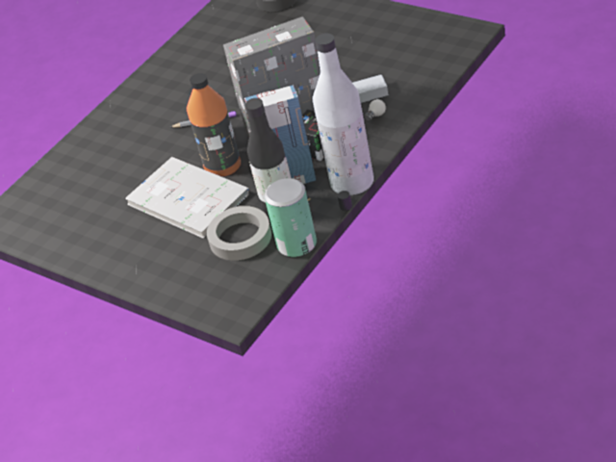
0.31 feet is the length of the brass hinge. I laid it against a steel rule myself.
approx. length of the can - 0.4 feet
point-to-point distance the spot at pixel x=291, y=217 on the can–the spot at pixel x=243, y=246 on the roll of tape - 0.4 feet
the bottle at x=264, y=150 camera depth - 6.8 feet
